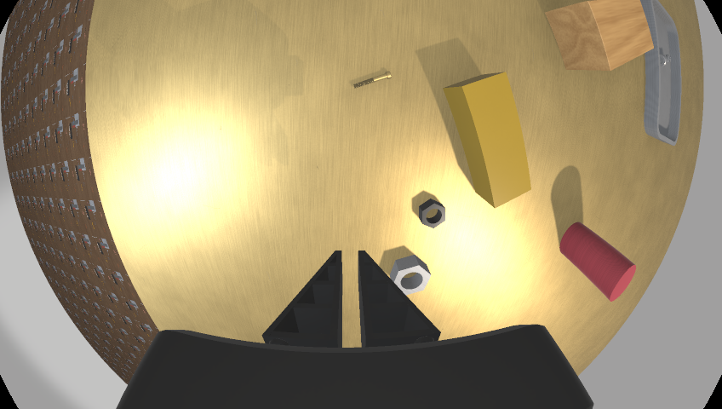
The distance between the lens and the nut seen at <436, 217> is 163 millimeters.
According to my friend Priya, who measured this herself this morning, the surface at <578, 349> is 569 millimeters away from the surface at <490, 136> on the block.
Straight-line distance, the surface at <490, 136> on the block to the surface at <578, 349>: 569 millimeters.
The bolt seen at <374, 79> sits 126 millimeters from the camera.
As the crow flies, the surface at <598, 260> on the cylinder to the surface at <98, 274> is 2746 millimeters.
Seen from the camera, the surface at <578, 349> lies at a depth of 322 millimeters.
